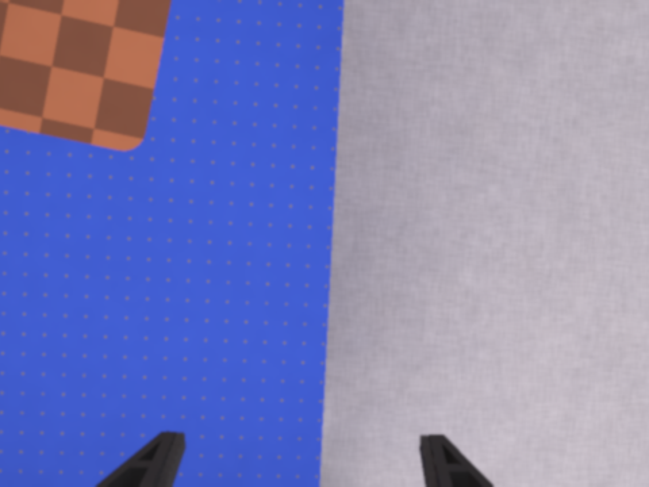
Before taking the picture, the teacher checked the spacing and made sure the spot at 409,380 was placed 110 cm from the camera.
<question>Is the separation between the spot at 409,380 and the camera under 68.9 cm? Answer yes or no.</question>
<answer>no</answer>
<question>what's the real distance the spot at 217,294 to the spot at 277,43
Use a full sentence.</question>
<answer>As the crow flies, the spot at 217,294 to the spot at 277,43 is 12.3 cm.</answer>
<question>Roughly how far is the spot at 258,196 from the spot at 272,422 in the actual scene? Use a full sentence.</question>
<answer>The 3D distance between the spot at 258,196 and the spot at 272,422 comes to 11.1 cm.</answer>
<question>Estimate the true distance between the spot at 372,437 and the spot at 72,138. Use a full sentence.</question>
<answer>In the real scene, the spot at 372,437 and the spot at 72,138 are separated by 87.5 cm, point to point.</answer>
